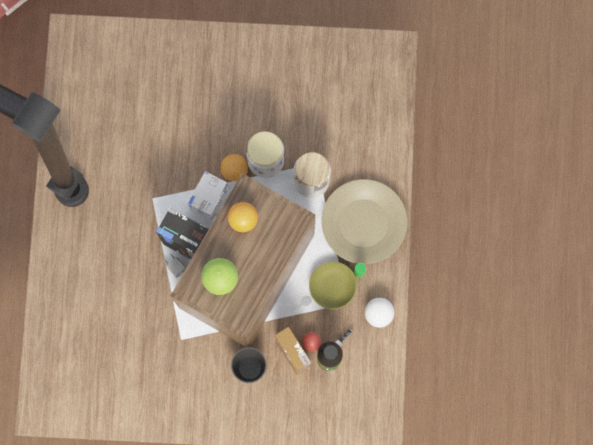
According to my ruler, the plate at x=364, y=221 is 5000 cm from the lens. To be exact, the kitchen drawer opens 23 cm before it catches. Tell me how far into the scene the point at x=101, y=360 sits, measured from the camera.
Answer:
I'd say 323 cm.
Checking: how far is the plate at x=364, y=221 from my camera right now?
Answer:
Roughly 328 cm. The 5000 cm figure must have the wrong number or unit.
